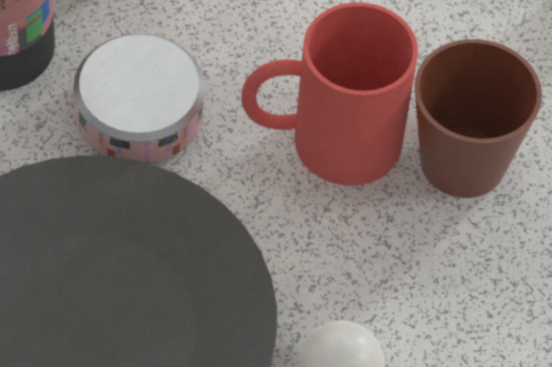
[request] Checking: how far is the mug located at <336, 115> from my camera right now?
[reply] The distance from the camera to the mug located at <336, 115> is 1.39 m.
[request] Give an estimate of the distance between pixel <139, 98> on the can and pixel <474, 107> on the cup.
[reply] The distance from pixel <139, 98> on the can to pixel <474, 107> on the cup is 0.22 m.
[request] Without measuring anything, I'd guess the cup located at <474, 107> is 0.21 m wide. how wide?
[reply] Edge to edge, the cup located at <474, 107> spans 0.07 m.
